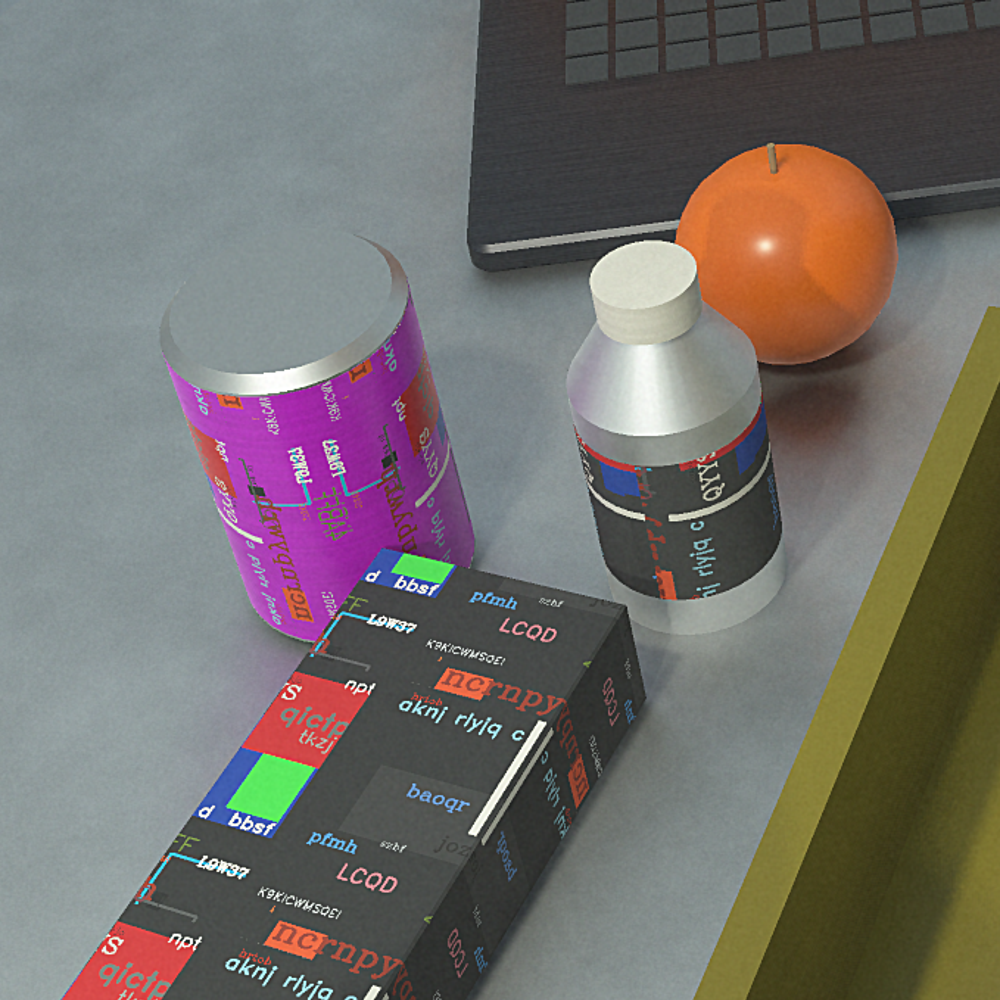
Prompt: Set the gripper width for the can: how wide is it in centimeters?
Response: About 7.2 centimeters across.

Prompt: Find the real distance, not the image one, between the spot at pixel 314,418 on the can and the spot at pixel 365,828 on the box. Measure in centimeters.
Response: Somewhere around 12.1 centimeters.

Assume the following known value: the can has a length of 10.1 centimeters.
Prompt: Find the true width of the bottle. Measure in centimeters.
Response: 5.4 centimeters wide.

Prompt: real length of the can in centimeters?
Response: The stated value is 10.1 centimeters.

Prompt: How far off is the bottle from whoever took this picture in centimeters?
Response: Depth: 75.9 centimeters.

